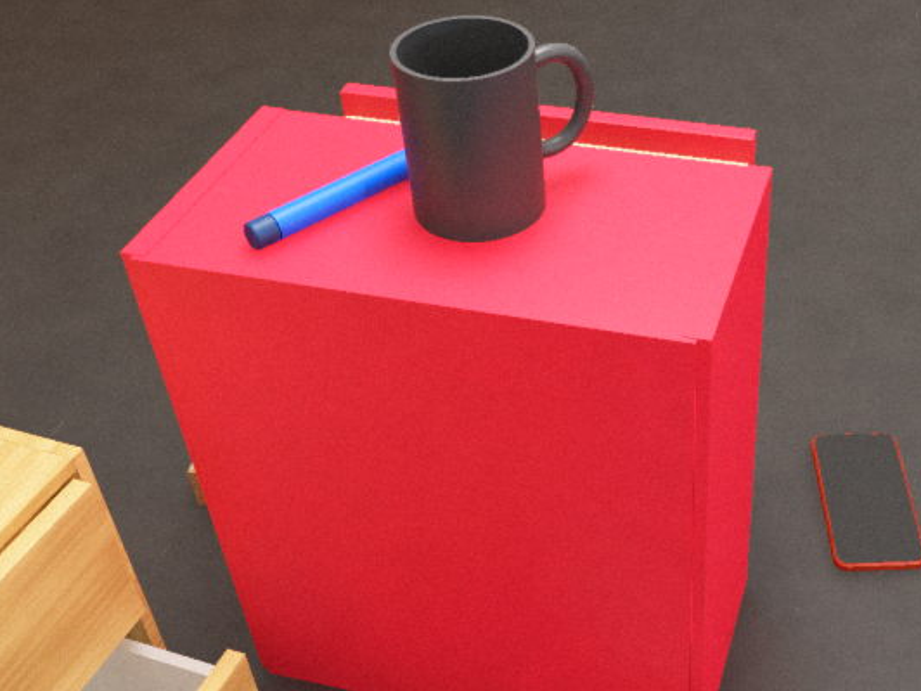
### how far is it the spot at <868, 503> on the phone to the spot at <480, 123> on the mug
Approx. 50.6 centimetres

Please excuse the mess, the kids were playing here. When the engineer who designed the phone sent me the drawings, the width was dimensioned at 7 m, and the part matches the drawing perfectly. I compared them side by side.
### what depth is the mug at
Approx. 63.2 centimetres

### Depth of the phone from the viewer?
Approx. 101 centimetres

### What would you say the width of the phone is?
Roughly 7 centimetres. The 7 m figure must have the wrong number or unit.

